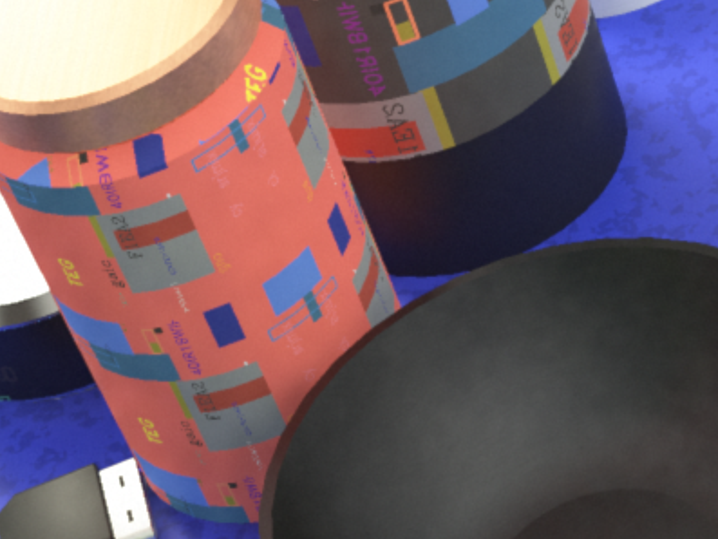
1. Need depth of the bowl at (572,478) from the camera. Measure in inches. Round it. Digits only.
26
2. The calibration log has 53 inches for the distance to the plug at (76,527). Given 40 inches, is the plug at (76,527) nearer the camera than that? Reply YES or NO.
NO
